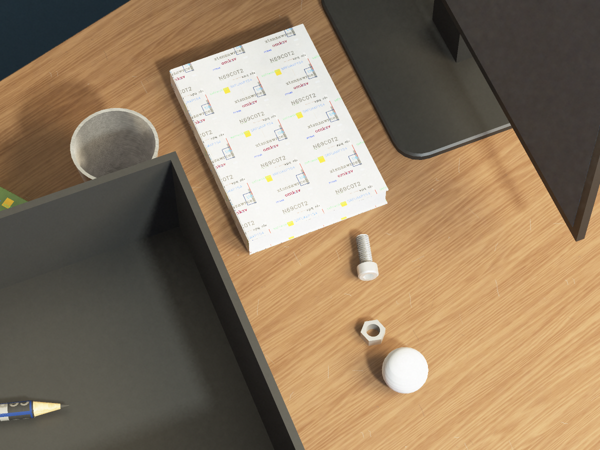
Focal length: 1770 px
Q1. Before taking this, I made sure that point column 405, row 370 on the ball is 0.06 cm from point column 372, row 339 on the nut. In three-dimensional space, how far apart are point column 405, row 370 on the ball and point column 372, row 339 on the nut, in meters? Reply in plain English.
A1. 0.06 cm can't be right. It looks like about 0.06 m.

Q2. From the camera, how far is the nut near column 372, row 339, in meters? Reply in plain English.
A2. 1.55 m from the camera.

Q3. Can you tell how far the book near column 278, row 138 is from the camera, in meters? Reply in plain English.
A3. About 1.63 m from the camera.

